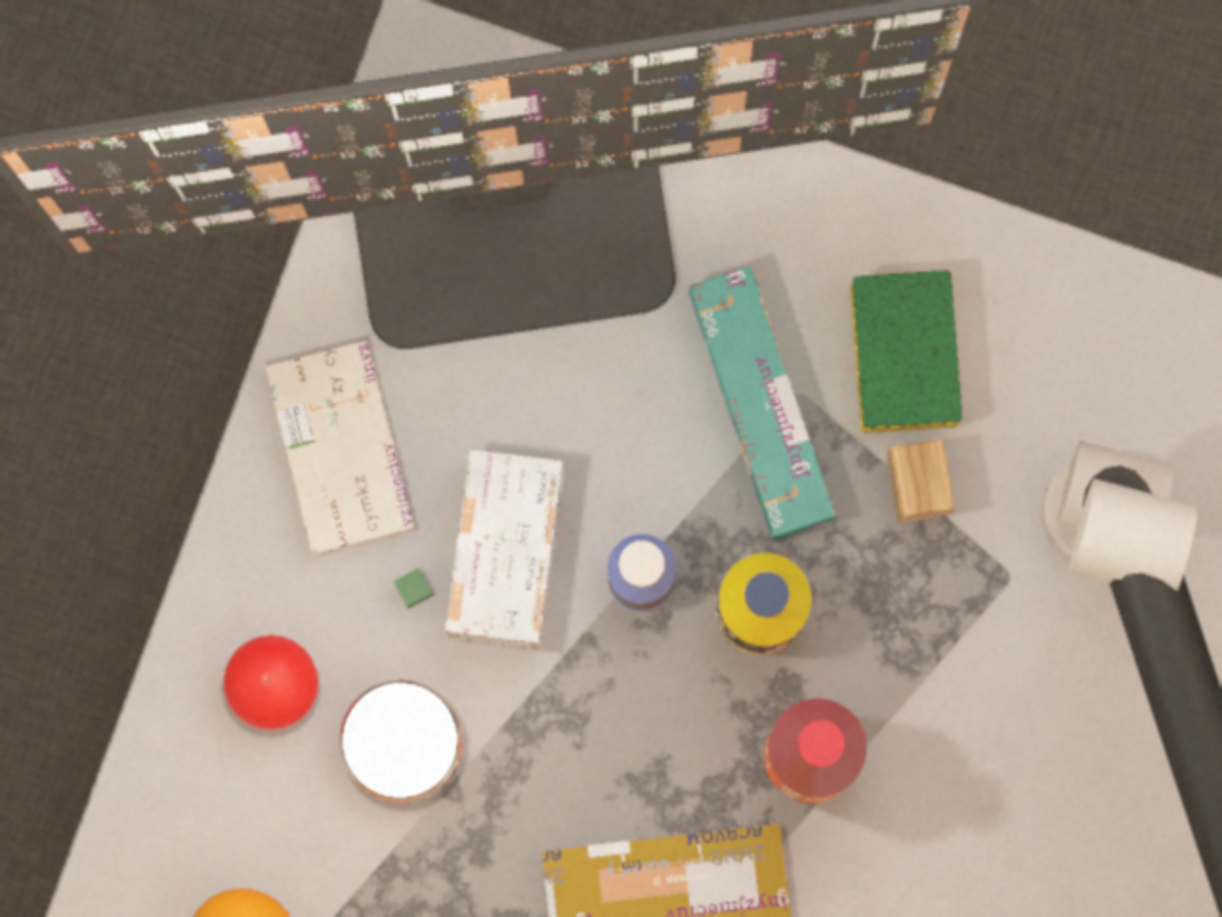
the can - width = 0.08m
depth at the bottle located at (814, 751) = 2.78m
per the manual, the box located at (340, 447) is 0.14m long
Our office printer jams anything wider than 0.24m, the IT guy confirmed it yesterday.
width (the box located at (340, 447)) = 0.07m
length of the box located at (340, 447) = 0.14m
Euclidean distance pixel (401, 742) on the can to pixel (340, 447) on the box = 0.22m
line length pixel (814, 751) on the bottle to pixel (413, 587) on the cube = 0.34m
